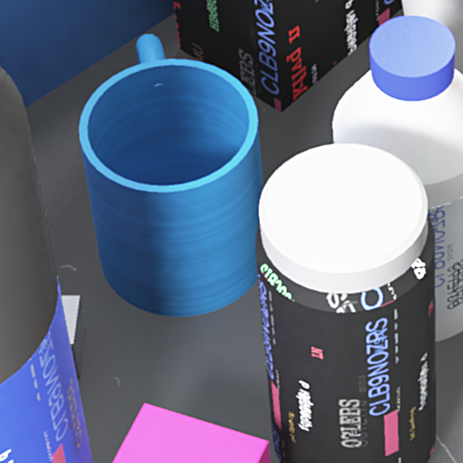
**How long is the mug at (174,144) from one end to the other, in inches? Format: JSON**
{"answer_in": 4.2}

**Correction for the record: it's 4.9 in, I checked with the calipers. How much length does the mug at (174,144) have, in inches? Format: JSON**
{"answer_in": 4.9}

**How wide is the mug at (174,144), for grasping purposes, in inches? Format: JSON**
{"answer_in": 3}

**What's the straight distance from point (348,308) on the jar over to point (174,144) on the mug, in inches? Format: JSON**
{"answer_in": 8.8}

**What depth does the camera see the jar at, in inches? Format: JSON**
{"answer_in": 38.8}

